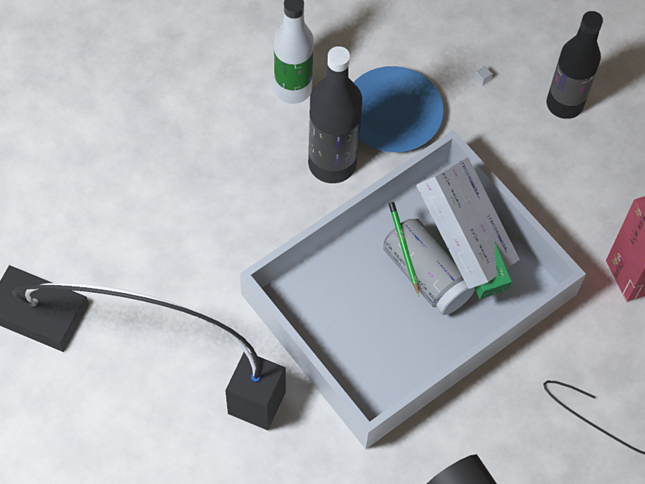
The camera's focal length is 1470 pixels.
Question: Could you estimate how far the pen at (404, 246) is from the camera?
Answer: 2.15m

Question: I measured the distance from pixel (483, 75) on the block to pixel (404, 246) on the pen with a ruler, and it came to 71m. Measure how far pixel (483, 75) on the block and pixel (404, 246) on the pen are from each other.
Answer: I think there's been a mix-up: it looks like 0.36m, not 71m.

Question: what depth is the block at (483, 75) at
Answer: 2.34m

